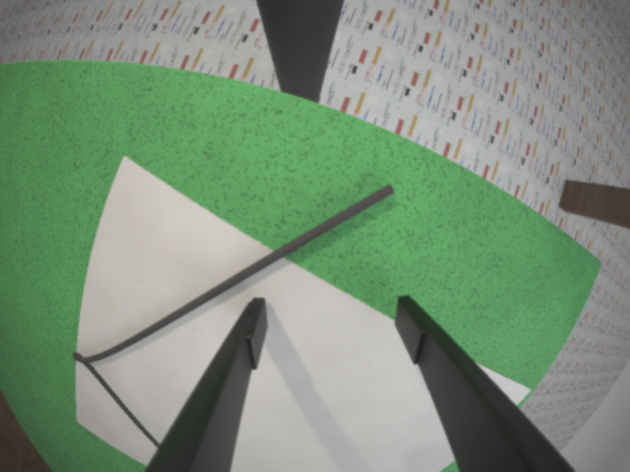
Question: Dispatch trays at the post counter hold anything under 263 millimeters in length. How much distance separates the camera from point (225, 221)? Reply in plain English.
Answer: Point (225, 221) sits about 126 millimeters away.

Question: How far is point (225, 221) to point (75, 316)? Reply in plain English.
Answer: roughly 145 millimeters

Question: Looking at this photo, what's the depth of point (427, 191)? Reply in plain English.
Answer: I'd say 127 millimeters.

